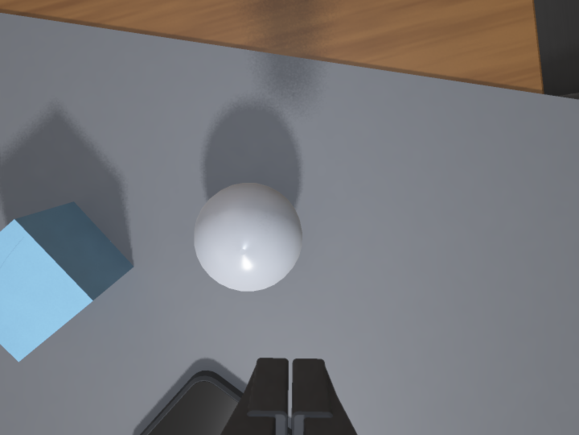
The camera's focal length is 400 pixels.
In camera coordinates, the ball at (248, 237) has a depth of 15.2 cm.
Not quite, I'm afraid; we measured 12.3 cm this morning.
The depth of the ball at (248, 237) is 12.3 cm.
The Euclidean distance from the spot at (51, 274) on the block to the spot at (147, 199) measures 4.5 cm.
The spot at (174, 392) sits 17.6 cm from the camera.
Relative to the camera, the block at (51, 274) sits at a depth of 12.8 cm.
